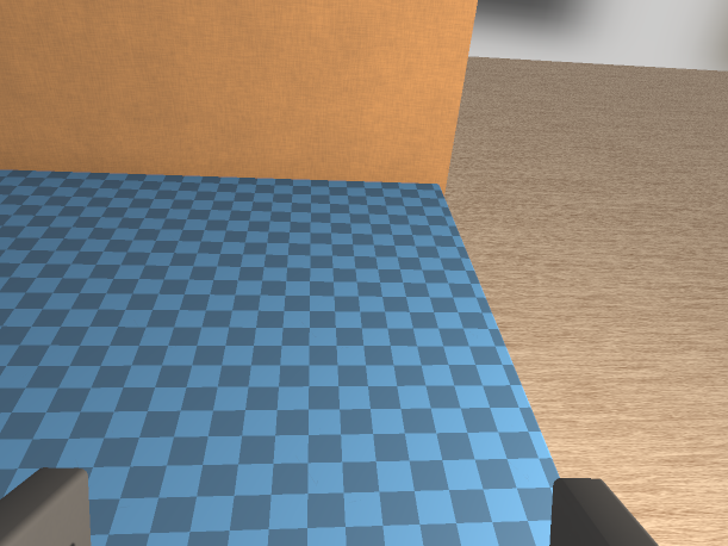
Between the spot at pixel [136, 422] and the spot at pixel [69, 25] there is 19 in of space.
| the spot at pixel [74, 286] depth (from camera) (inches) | 21 |
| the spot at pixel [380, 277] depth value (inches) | 23 |
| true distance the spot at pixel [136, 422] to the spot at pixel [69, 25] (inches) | 19 |
